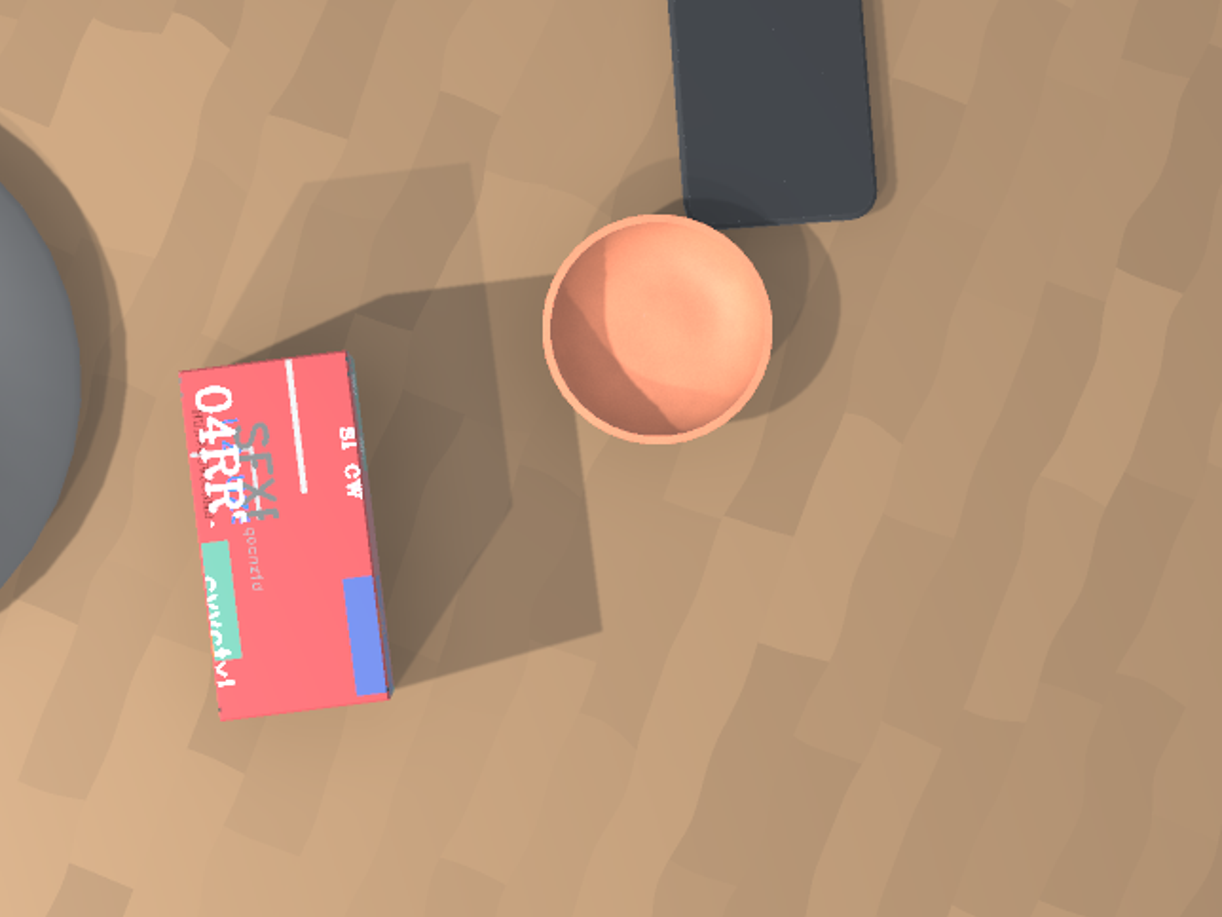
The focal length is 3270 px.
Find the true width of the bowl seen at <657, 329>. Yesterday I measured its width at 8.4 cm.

8.4 cm

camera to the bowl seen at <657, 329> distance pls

122.3 cm

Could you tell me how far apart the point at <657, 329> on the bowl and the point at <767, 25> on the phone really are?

12.1 cm

